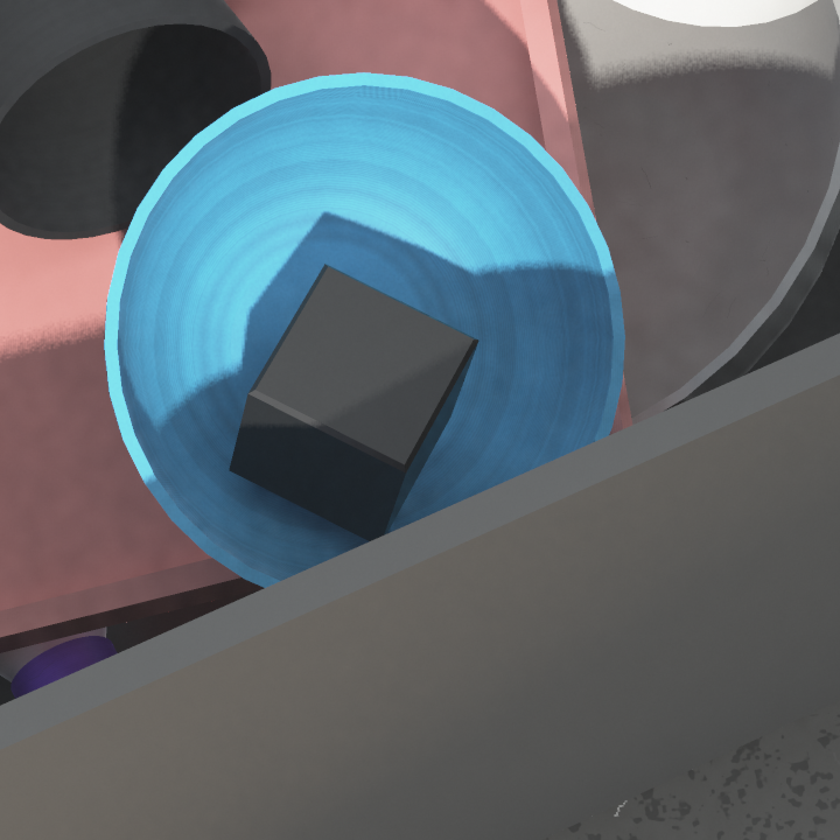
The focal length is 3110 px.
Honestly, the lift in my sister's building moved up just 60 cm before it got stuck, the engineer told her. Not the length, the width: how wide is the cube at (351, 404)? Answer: 4.5 cm
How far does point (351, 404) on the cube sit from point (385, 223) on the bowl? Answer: 7.3 cm
